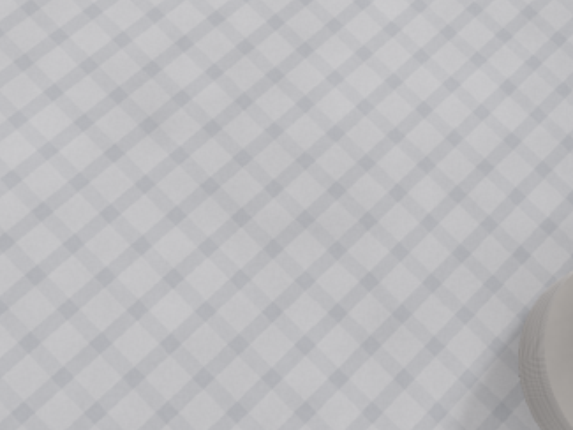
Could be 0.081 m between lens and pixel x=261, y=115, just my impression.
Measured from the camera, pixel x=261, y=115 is 0.229 m away.
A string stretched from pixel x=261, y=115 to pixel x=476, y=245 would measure 0.07 m.
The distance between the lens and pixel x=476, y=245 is 0.221 m.
